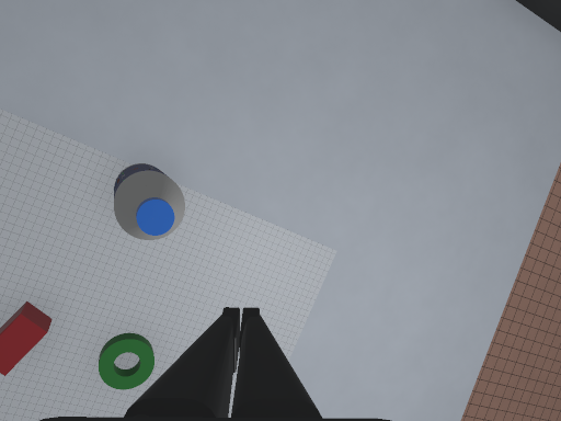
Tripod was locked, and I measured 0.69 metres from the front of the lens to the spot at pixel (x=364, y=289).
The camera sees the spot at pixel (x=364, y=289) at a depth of 0.69 metres.
